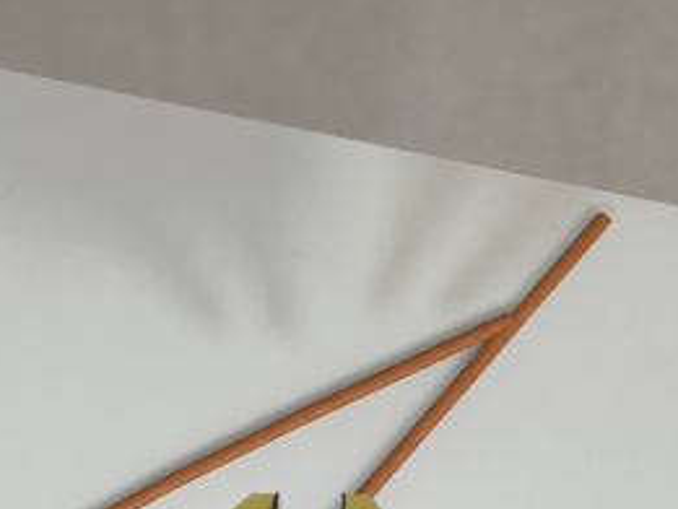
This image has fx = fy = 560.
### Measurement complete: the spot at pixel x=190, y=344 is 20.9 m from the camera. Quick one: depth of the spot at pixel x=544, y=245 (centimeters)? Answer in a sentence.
The camera is 21.1 centimetres from the spot at pixel x=544, y=245.

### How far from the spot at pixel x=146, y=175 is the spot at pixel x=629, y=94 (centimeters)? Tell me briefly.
Roughly 116.4 centimetres.

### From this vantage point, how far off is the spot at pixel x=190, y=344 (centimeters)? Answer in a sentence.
About 20.9 centimetres, going by the photo. Is 20.9 m a typo?

